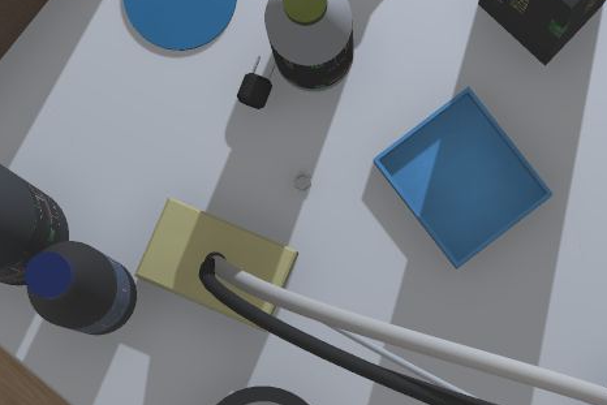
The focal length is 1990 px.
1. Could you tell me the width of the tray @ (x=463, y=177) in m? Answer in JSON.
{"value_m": 0.09}
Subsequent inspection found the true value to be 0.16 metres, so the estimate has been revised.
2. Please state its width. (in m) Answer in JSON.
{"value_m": 0.16}
